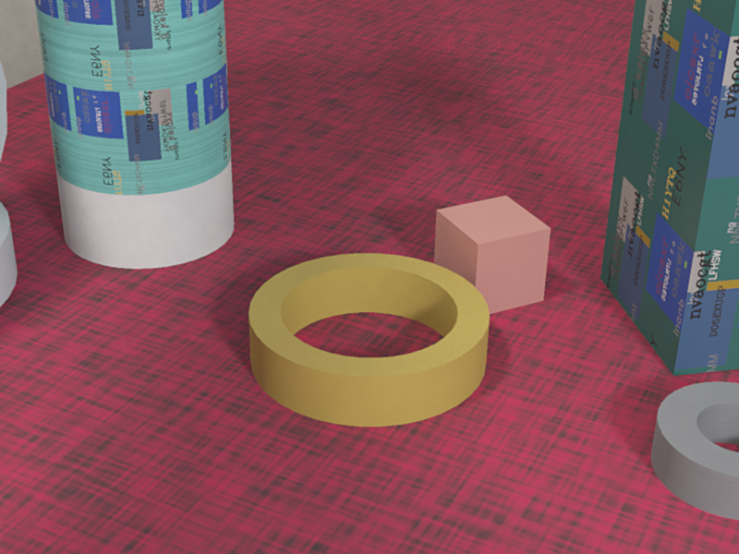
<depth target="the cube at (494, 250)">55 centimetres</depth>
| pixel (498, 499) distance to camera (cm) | 44.7 |
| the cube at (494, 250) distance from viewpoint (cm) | 55 |
